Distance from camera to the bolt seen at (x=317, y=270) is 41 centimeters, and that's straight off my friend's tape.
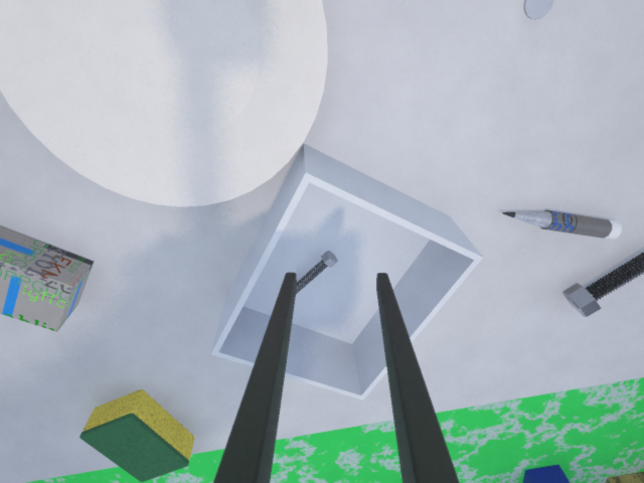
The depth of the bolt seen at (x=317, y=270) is 41 centimeters.
